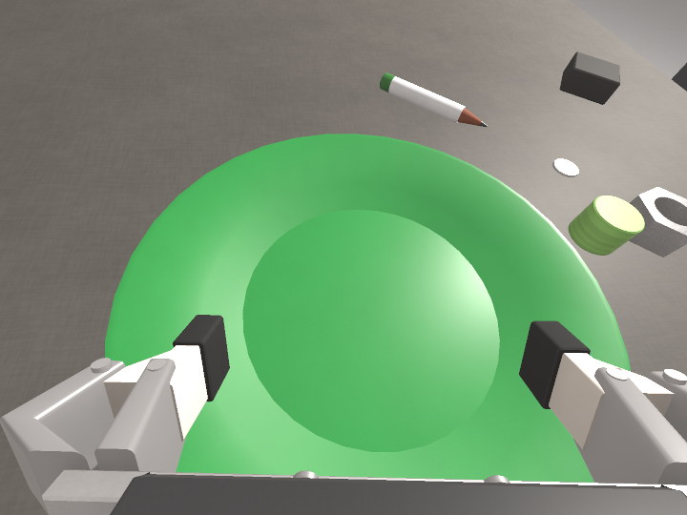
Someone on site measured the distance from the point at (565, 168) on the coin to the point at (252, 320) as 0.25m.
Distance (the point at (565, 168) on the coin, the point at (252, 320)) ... 0.25m
